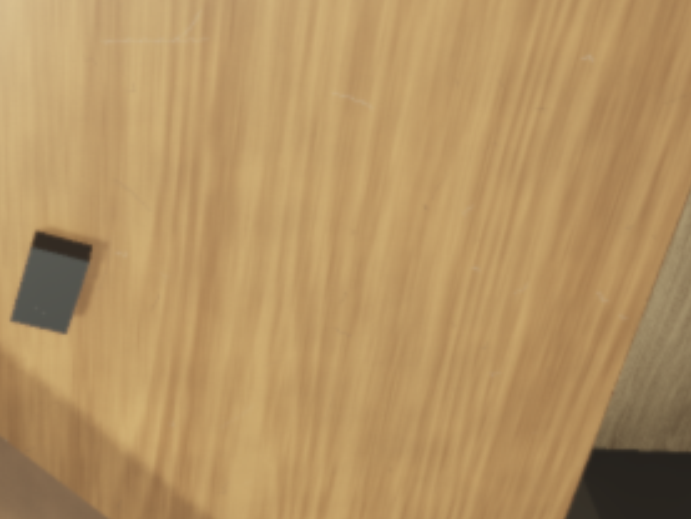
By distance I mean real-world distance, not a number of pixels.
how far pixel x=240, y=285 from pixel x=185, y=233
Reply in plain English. roughly 29 mm
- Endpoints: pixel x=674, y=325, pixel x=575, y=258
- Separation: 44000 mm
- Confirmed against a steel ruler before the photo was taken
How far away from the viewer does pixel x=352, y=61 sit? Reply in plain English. I'd say 325 mm.
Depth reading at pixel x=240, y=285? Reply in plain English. That's 368 mm.
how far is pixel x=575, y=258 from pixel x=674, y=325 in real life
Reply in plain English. Roughly 985 mm. The 44000 mm figure must have the wrong number or unit.
